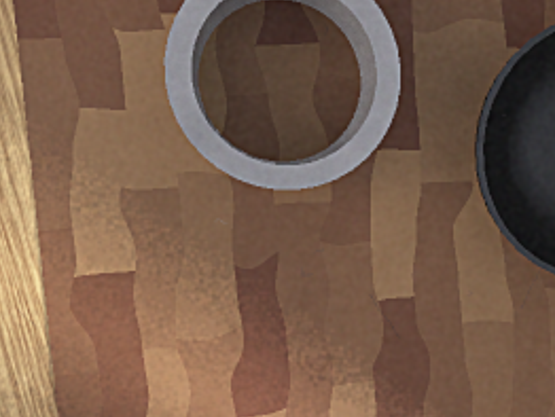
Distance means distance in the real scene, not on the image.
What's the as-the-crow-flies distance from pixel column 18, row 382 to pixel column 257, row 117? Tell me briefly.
Roughly 16.5 centimeters in a straight line.
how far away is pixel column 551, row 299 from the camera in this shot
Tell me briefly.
About 39.8 centimeters.
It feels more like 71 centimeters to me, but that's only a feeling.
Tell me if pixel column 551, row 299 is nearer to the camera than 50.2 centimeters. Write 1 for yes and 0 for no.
1
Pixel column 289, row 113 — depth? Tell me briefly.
Somewhere near 38.5 centimeters.
